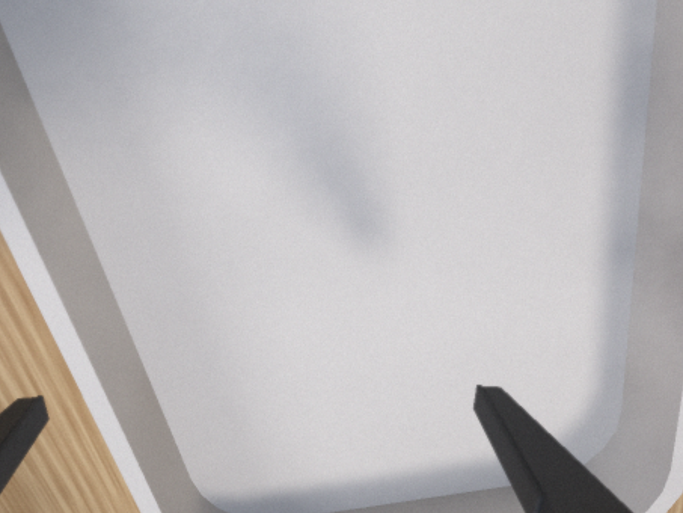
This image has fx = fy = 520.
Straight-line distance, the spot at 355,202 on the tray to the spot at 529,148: 5.3 cm.
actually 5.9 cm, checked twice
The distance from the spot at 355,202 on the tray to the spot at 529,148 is 5.9 cm.
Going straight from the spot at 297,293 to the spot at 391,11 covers 9.7 cm.
